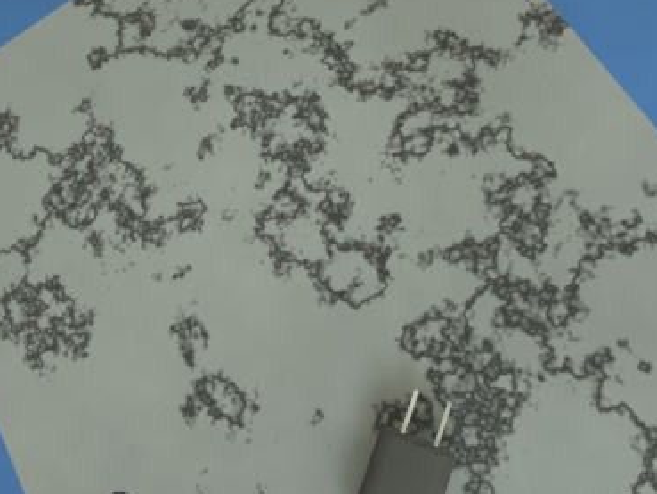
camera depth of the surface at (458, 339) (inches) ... 10
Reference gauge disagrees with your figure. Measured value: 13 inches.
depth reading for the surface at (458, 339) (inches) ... 13
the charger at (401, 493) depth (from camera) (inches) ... 12
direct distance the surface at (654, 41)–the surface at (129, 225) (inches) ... 12
